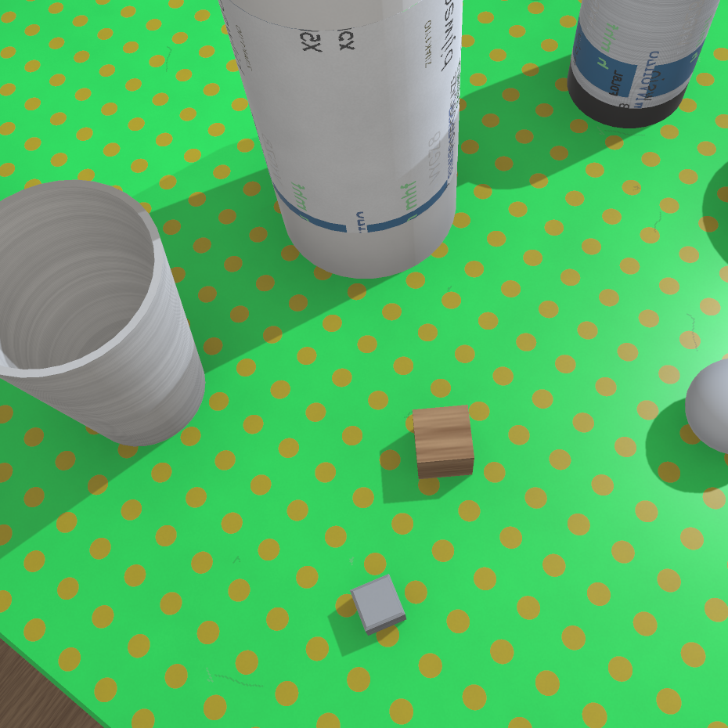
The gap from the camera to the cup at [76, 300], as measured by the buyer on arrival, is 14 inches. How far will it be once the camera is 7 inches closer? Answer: 7 inches
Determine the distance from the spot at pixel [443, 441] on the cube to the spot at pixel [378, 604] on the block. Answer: 3 inches
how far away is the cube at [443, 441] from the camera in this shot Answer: 13 inches
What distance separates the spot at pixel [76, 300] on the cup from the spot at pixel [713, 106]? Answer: 13 inches
